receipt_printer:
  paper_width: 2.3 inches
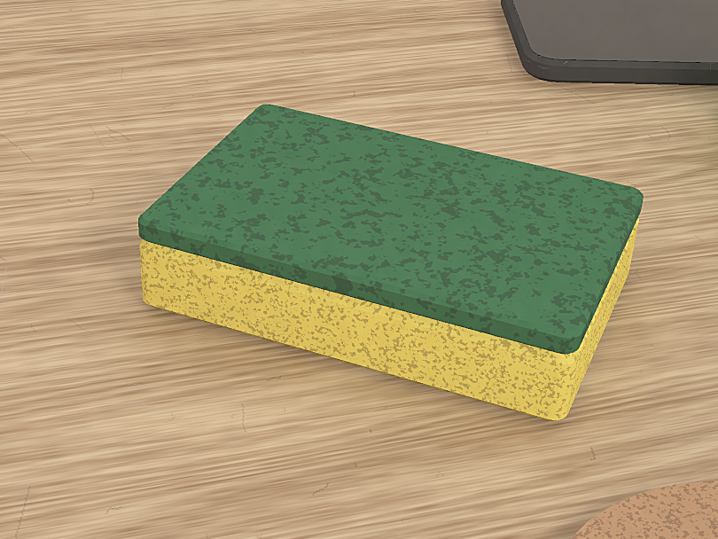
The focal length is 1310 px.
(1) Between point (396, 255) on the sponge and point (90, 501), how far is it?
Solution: My estimate is 3.5 inches.
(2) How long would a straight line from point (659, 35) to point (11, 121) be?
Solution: Approximately 8.7 inches.
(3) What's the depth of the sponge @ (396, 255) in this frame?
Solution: 11.8 inches, roughly.
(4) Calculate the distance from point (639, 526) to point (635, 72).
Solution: My estimate is 8.5 inches.
